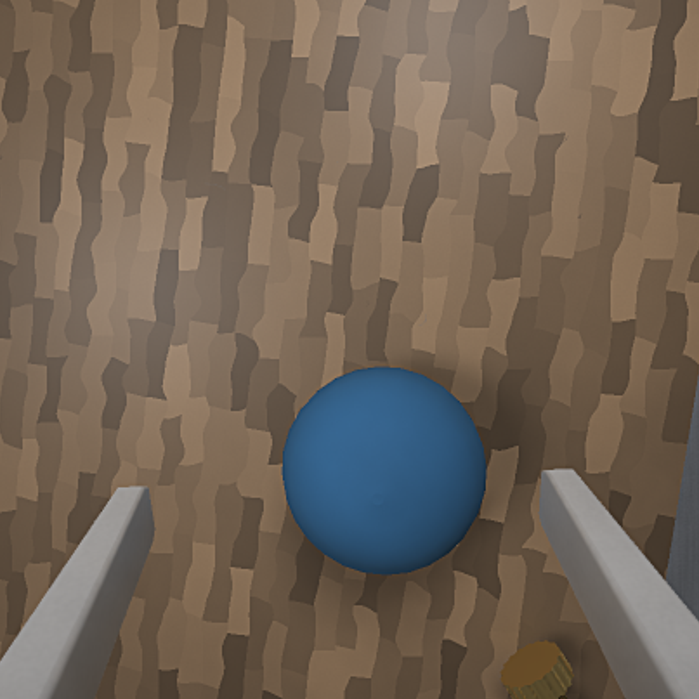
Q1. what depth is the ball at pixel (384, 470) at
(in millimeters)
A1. 197

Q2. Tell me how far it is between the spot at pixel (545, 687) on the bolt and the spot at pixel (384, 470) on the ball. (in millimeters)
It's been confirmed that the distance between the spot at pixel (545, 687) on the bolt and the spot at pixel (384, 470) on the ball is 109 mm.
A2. 109

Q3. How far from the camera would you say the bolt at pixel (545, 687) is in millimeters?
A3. 243

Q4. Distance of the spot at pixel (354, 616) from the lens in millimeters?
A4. 272

